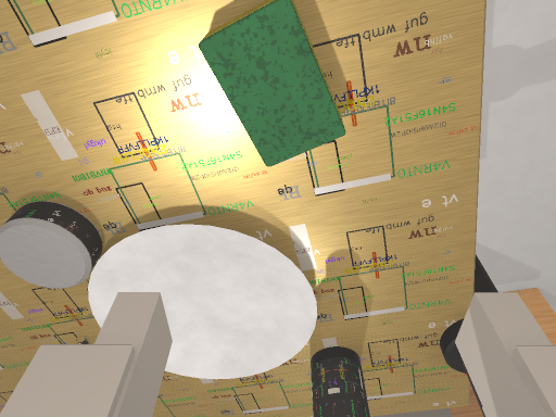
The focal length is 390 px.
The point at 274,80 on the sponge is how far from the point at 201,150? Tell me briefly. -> 99 mm or so.
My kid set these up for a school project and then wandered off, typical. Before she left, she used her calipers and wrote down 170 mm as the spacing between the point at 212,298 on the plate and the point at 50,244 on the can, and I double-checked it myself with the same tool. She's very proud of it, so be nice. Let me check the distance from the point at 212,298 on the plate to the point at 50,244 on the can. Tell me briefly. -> 170 mm, as you mentioned.
